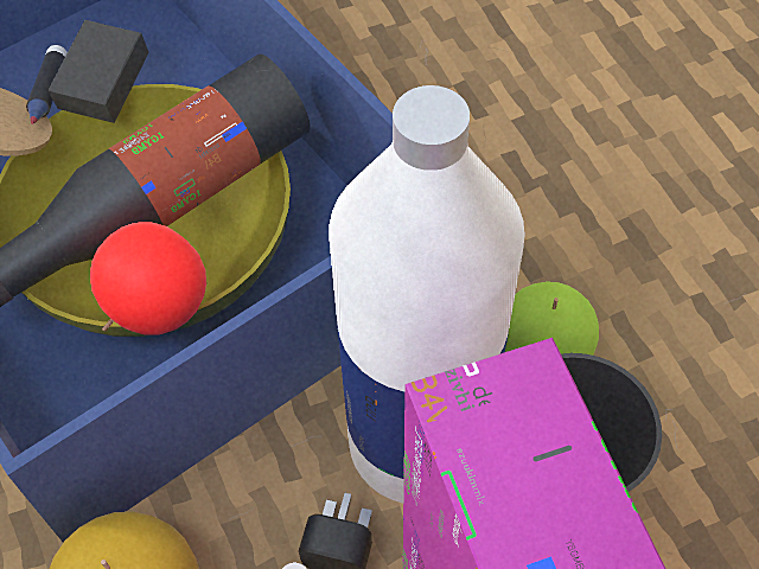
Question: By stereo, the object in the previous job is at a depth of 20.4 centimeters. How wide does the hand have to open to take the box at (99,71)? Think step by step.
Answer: Distance ≈ 73.8 cm
Endpoints: (67, 54), (130, 86)
Span in the image = √((130 - 67)² + (86 - 54)²) = 71 px
Focal length ≈ 1080 px
Physical span = distance × span in the image / focal length = 73.8 × 71 / 1080 = 4.9 cm
